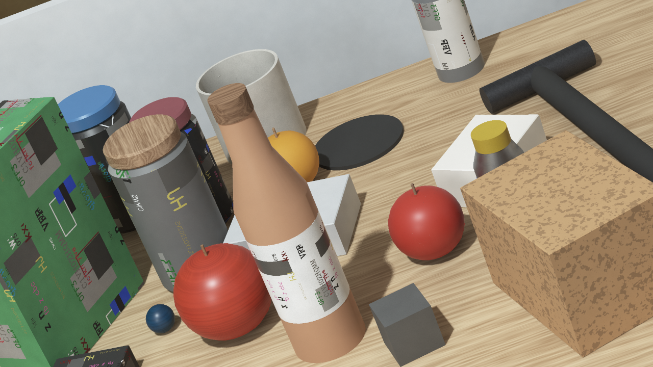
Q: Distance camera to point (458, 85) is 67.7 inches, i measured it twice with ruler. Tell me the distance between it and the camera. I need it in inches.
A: 67.7 inches
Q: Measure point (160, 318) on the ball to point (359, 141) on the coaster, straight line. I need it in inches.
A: 12.9 inches
